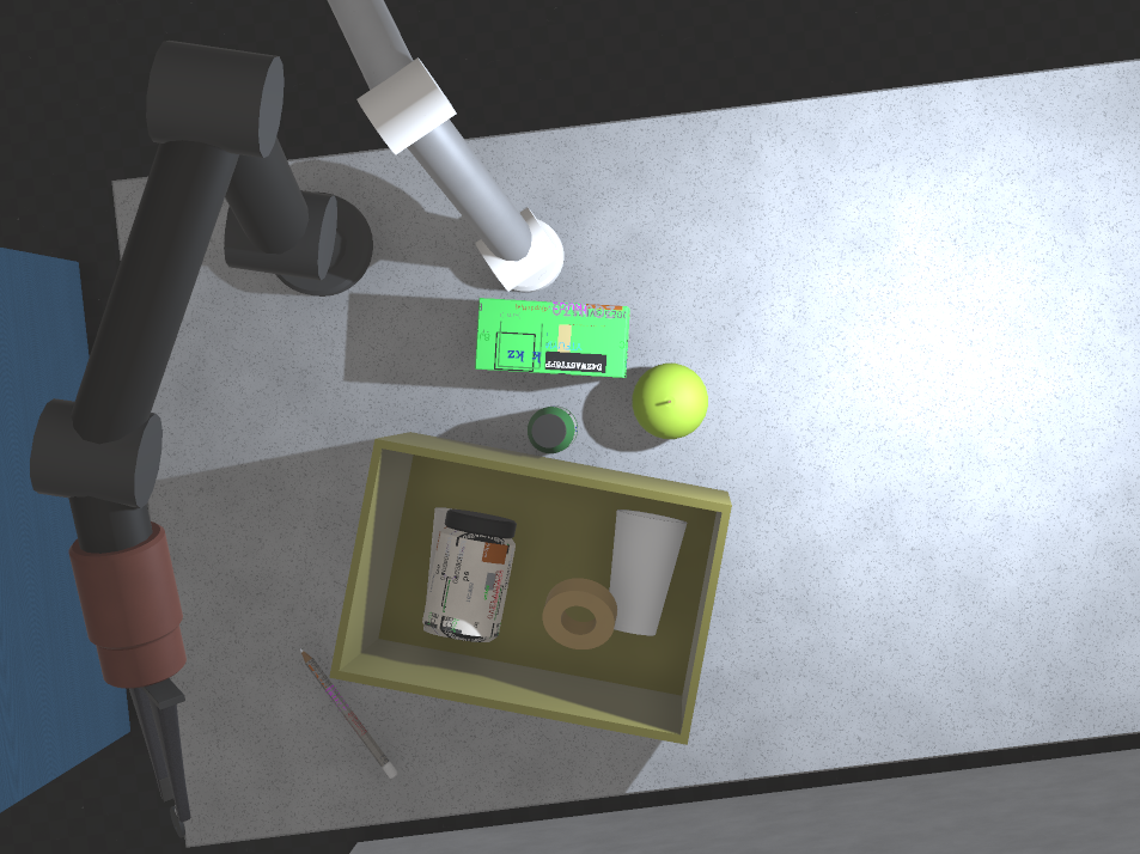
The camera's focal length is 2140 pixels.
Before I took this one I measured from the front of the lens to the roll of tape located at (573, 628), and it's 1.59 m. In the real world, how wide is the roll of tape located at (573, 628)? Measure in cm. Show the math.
Depth = 159.0 cm (your figure)
Endpoints: (546, 604), (614, 623)
Size in pixels = √((614 − 546)² + (623 − 604)²) = 71 px
Physical size = depth × size in pixels ÷ focal length = 159.0 × 71 ÷ 2140 = 5.3 cm
